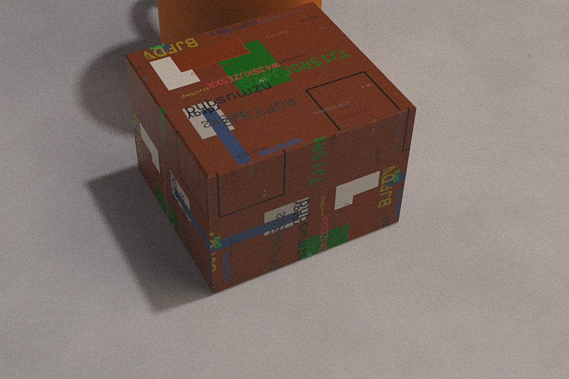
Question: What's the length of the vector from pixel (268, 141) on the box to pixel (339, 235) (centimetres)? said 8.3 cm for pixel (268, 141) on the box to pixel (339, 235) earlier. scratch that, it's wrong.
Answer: 6.2 cm

